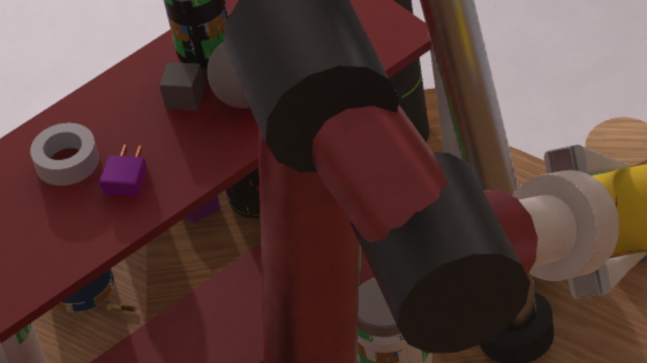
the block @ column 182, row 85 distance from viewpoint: 1.84 m
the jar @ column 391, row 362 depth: 1.94 m
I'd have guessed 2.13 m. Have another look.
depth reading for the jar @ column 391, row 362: 1.94 m
